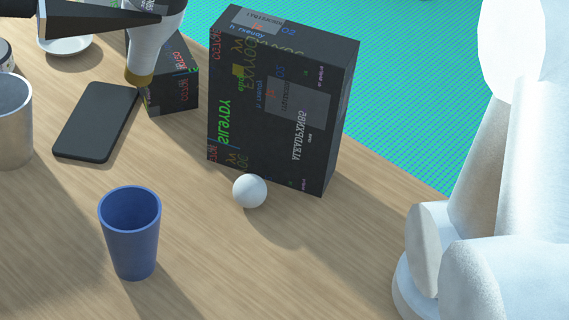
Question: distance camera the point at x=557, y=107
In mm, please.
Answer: 499

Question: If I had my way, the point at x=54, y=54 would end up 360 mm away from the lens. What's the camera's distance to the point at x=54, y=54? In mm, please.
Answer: 1057

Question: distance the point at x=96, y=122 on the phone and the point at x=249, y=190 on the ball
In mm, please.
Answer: 250

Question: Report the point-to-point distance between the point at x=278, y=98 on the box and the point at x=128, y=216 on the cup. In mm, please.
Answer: 216

